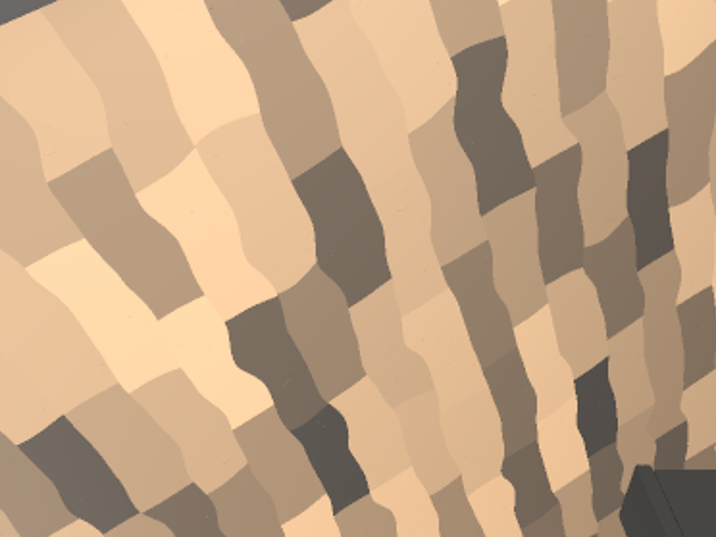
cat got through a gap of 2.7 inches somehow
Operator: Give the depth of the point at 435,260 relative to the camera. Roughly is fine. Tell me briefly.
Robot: Relative to the camera, the point at 435,260 sits at a depth of 25 inches.
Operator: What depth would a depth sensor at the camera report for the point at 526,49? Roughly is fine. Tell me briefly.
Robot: Seen from the camera, the point at 526,49 lies at a depth of 23 inches.
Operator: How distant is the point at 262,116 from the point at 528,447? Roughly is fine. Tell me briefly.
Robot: The 3D distance between the point at 528,447 and the point at 262,116 comes to 17 inches.
